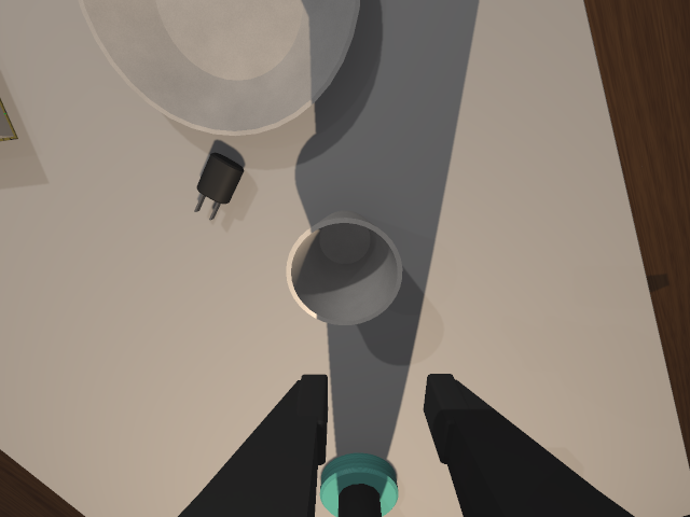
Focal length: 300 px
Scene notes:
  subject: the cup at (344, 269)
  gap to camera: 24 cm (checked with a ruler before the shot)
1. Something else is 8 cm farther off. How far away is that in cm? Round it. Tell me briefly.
It works out to 32 cm.
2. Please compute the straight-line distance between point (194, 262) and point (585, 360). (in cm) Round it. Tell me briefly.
A string stretched from point (194, 262) to point (585, 360) would measure 37 cm.
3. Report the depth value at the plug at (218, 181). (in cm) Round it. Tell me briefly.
The plug at (218, 181) is at a depth of 21 cm.
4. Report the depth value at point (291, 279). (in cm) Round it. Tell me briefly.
Seen from the camera, point (291, 279) lies at a depth of 17 cm.
